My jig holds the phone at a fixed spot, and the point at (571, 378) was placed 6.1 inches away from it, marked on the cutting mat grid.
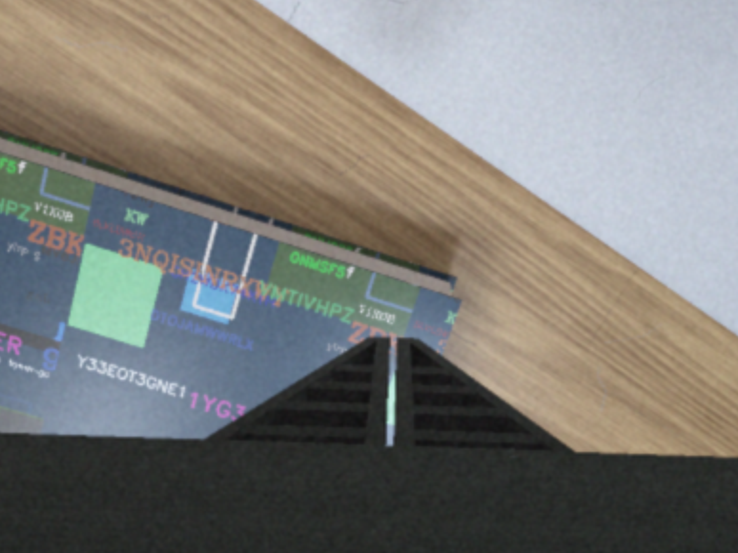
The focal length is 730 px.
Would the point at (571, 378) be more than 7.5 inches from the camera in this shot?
nope
